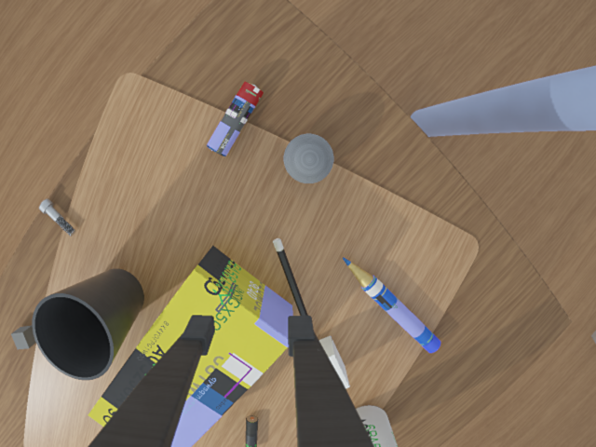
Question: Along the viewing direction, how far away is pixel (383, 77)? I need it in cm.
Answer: 119.7

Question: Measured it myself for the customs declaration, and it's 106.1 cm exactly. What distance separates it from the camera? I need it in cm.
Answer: 106.1

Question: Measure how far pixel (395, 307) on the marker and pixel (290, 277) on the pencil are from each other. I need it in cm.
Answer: 9.8

